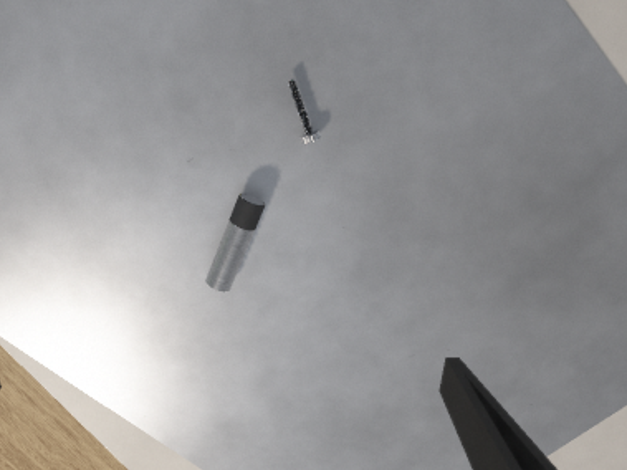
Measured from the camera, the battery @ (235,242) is 32.4 cm away.
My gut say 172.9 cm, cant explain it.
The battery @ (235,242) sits 32.4 cm from the camera.
